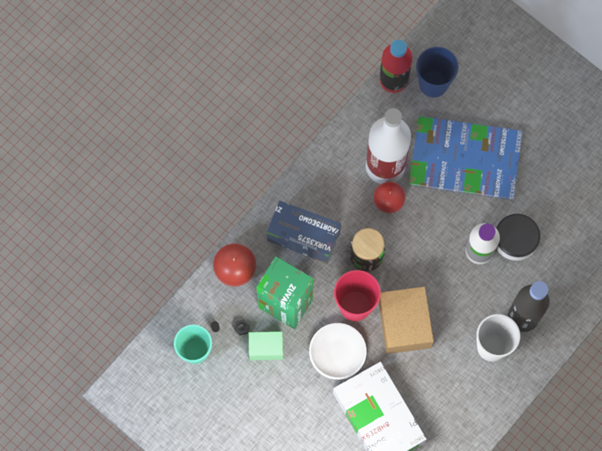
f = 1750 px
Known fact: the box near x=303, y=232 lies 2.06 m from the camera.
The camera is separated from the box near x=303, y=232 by 2.06 m.
